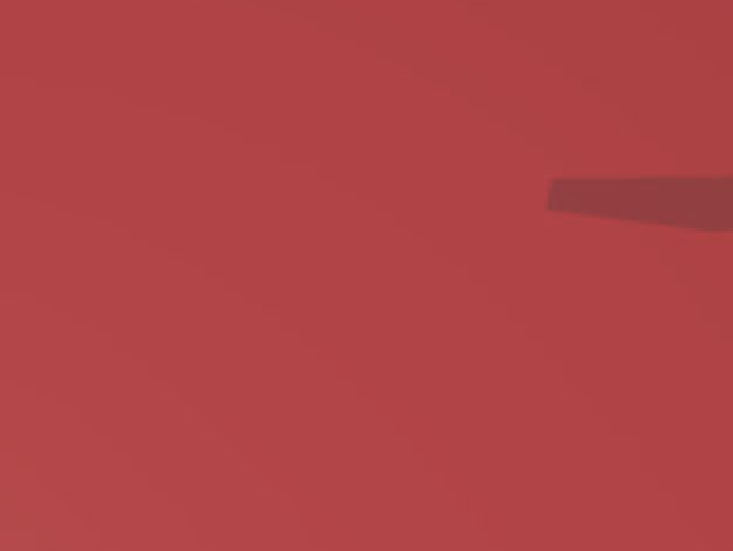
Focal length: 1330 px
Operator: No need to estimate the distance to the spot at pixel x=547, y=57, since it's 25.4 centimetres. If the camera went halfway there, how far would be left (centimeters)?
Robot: 12.7 centimetres.
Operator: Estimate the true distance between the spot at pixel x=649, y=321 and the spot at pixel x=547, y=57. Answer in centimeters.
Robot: 5.4 centimetres.
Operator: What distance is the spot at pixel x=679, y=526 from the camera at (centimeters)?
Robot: 24.4 centimetres.
